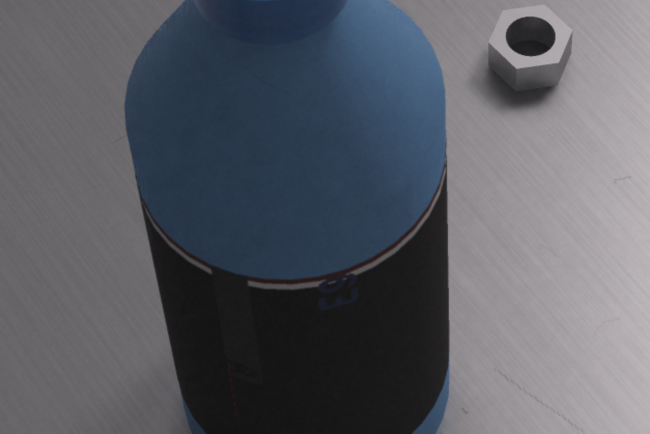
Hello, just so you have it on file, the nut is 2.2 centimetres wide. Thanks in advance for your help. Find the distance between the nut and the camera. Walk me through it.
True size ~ 2.2 cm (your figure)
Edge pixels: (488, 47), (571, 47)
Apparent size = 571 - 488 = 83 px
Focal length ~ 2340 px
Distance = focal length * true size / apparent size = 2340 * 2.2 / 83 = 62.0 cm
